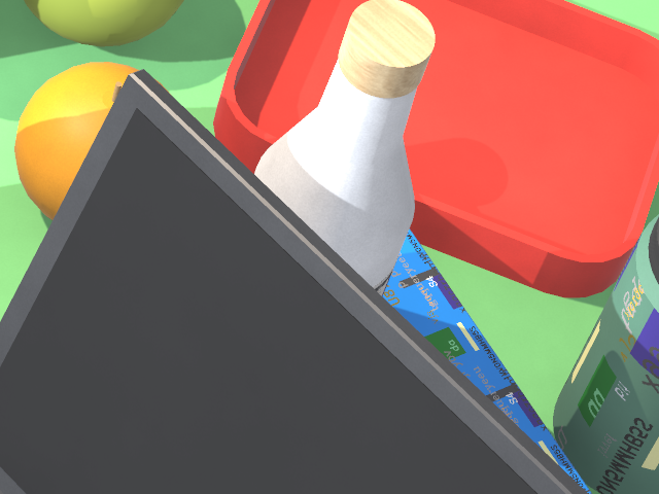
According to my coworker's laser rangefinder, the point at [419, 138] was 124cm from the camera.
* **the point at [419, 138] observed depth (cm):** 124
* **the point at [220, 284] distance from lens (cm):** 99
